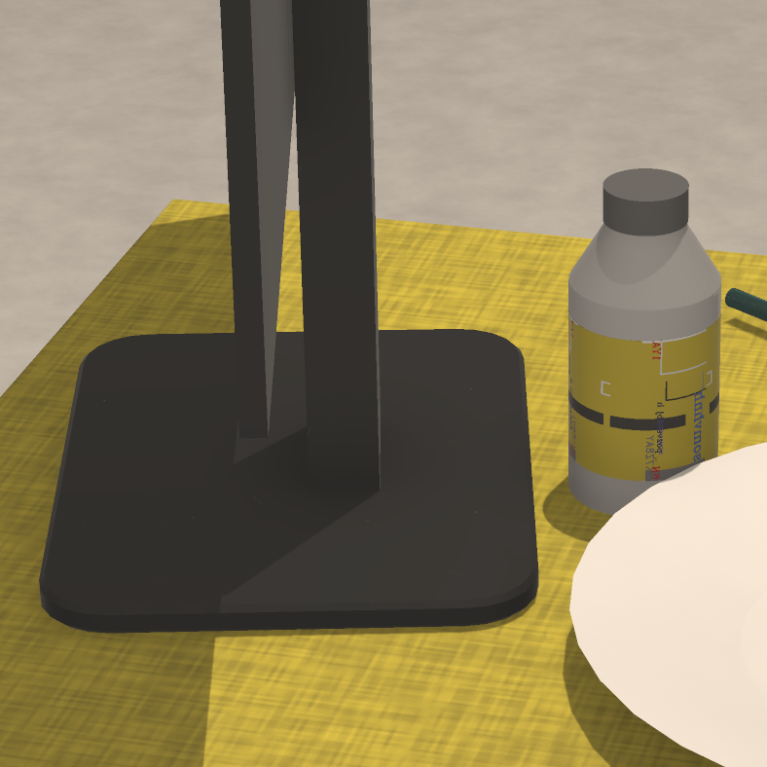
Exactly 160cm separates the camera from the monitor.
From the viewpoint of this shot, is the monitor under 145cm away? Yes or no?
No.
